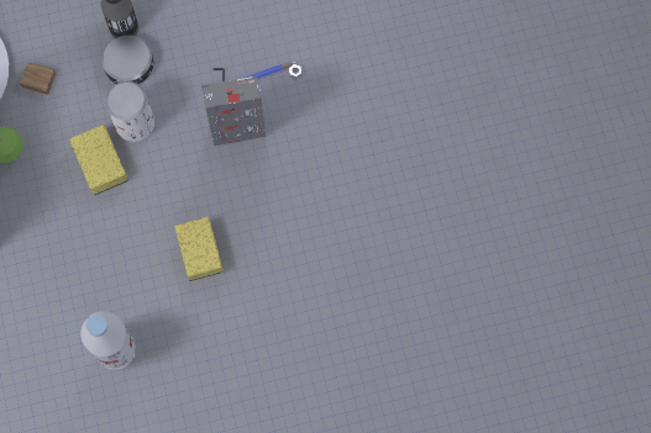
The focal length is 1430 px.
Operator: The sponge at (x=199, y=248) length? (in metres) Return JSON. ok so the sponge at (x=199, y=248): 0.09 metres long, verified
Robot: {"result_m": 0.09}
